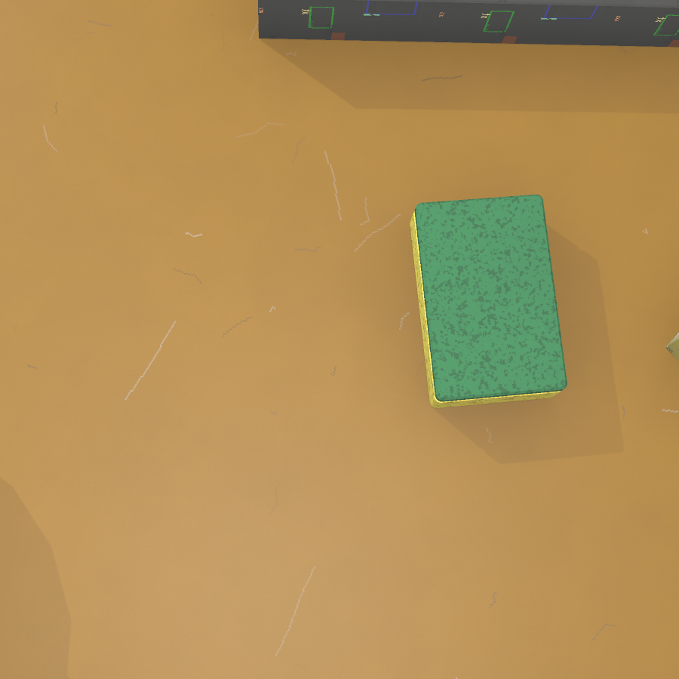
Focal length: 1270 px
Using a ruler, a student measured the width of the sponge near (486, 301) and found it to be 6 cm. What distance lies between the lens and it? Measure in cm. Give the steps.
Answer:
Physical size = 6.0 cm (your figure)
Opposite edges: (420, 307), (555, 292)
Size in the image = √((555 - 420)² + (307 - 292)²) = 136 px
Distance from the camera = focal length × physical size / size in the image = 1270 × 6.0 / 136 = 56.0 cm
